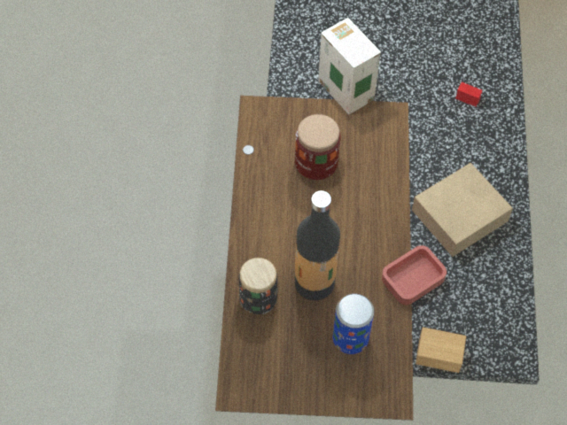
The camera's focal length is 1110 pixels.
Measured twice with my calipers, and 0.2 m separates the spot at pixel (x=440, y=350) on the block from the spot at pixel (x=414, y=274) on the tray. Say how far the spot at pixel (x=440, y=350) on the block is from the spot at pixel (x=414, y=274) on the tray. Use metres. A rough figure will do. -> I get 0.2 m.
